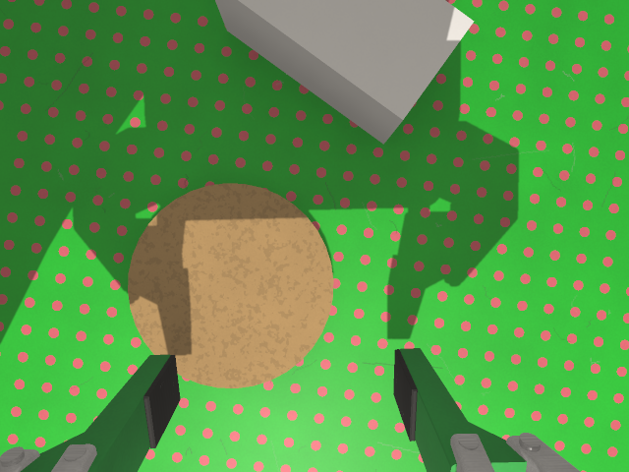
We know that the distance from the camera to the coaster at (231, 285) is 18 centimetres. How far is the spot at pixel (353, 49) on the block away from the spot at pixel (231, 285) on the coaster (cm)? about 11.5 centimetres
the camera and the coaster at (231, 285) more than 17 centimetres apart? yes
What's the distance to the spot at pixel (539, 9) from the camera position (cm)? about 18.7 centimetres
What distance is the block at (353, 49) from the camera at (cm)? about 14.7 centimetres
